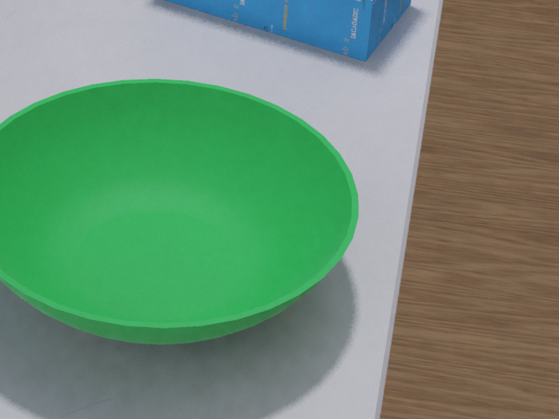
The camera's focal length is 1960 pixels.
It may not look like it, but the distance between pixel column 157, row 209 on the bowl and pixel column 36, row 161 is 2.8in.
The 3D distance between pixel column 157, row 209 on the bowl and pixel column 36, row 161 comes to 2.8in.
